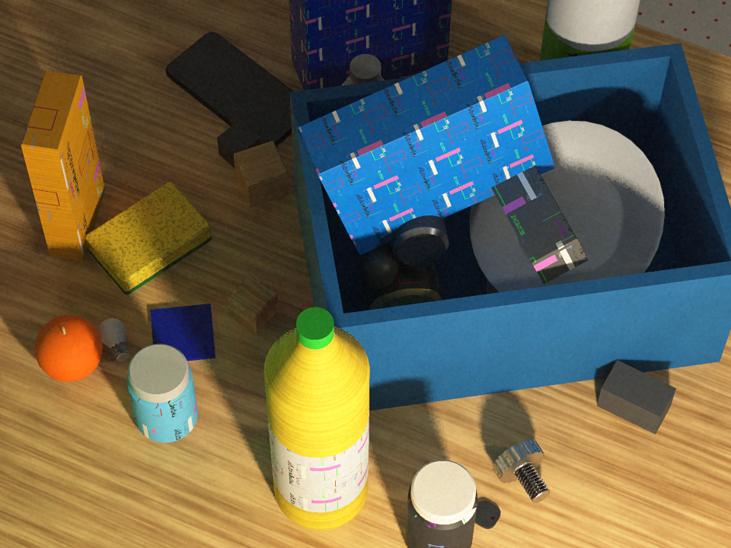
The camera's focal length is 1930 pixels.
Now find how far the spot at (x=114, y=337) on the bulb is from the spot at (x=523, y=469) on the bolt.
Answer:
Somewhere around 0.41 meters.
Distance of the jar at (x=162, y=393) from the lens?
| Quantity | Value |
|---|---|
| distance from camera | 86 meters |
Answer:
About 1.75 meters, going by the photo. Is 86 meters a typo?
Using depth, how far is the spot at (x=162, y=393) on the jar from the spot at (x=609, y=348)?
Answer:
Just about 0.42 meters.
